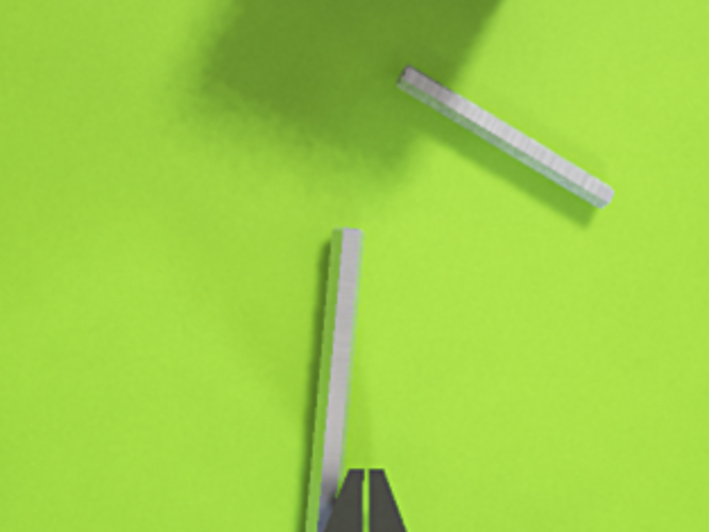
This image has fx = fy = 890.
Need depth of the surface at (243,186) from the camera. 17.6 cm.
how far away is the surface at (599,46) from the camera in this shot 19.3 cm.
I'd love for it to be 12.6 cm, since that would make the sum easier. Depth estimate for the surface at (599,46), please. 19.3 cm.
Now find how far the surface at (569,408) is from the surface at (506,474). 2 cm.
